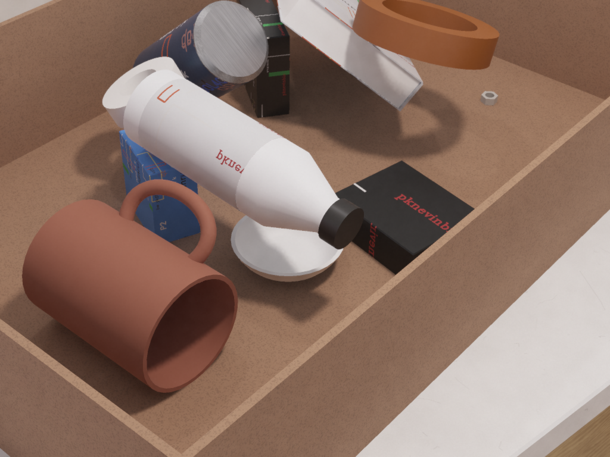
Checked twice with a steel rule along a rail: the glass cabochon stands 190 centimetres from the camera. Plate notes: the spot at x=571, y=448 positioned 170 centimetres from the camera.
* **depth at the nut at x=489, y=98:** 90 centimetres
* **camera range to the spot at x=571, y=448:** 170 centimetres
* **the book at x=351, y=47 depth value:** 79.6 centimetres
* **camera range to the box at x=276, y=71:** 85.7 centimetres
